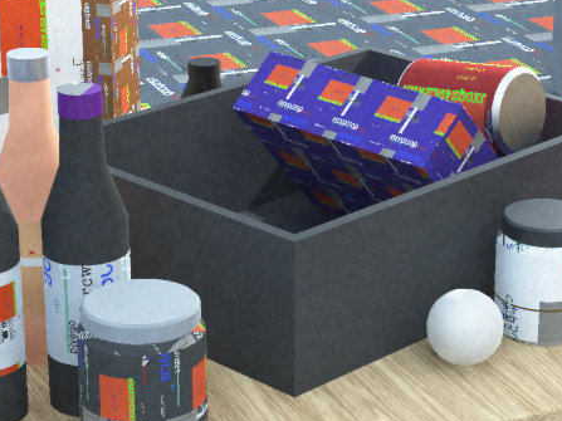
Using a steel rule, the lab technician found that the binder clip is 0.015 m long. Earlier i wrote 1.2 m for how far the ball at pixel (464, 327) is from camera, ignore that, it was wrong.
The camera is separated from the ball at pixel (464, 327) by 1.35 m.
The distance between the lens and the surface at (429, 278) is 1.41 m.
